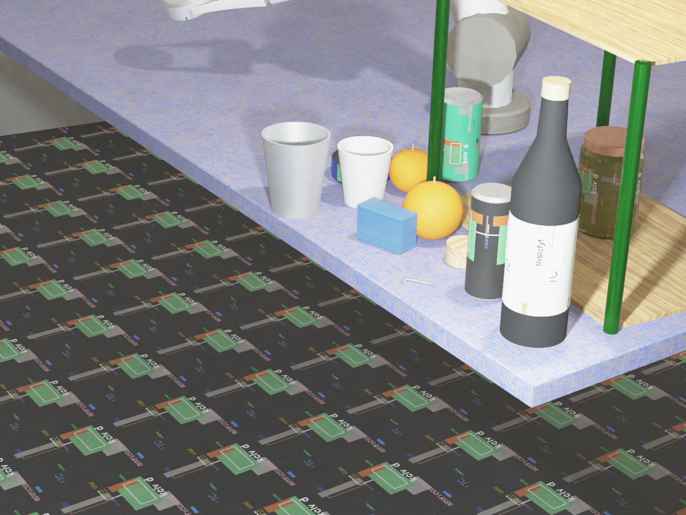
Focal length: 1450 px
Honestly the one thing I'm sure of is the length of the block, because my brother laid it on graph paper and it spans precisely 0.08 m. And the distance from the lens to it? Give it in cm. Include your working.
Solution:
Physical span = 8.0 cm (from the question)
Endpoints: (357, 216), (416, 236)
Span in pixels = sqrt((416 - 357)^2 + (236 - 216)^2) = 62 px
Depth = focal length * physical span / span in pixels = 1450 * 8.0 / 62 = 187.1 cm
